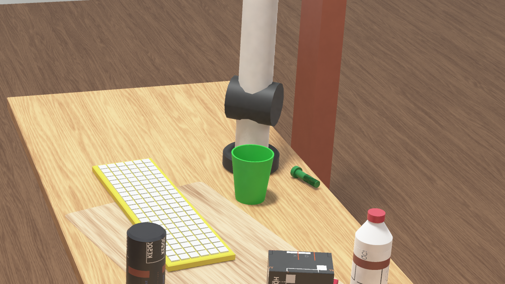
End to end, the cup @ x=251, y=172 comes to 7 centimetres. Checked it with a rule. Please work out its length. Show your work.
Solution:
Actual size ≈ 7.0 cm (given)
So the length is 7.0 cm.
